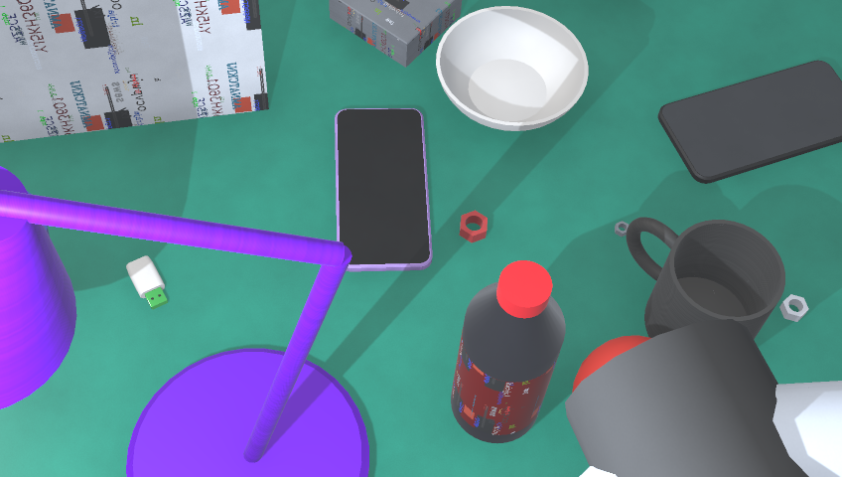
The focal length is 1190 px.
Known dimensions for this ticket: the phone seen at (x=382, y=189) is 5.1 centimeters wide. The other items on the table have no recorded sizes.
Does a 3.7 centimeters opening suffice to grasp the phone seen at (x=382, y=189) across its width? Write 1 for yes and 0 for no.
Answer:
0
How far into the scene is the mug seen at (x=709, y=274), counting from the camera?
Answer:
approximately 64.5 centimeters
